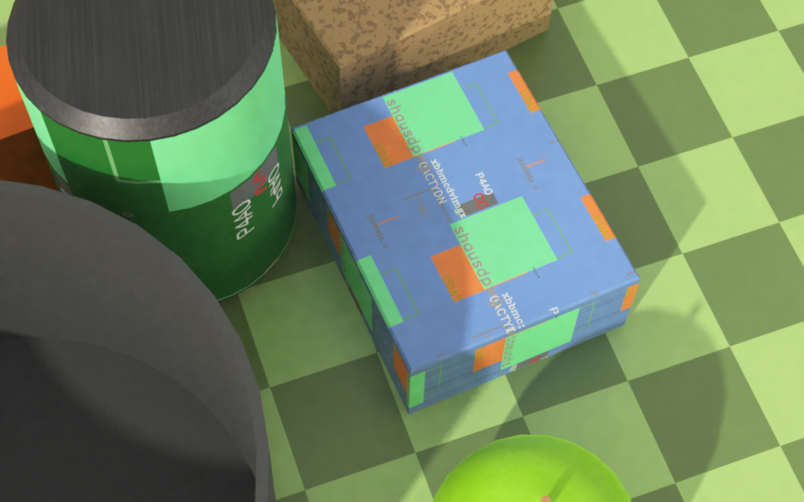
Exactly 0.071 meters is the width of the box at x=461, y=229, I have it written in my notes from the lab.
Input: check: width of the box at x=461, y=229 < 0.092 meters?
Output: yes
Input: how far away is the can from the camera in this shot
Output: 0.326 meters
